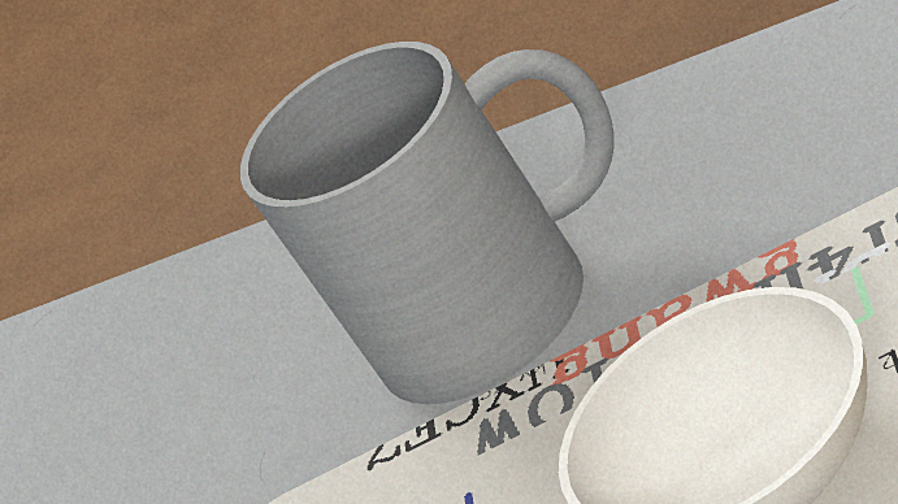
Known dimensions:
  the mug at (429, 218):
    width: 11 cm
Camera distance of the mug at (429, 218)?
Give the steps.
Real size = 11.0 cm (given)
Edges: (318, 293), (599, 91)
Apparent size = √((599 − 318)² + (293 − 91)²) = 346 px
Focal length ≈ 3450 px
Depth = focal length × real size ÷ apparent size = 3450 × 11.0 ÷ 346 = 109.7 cm
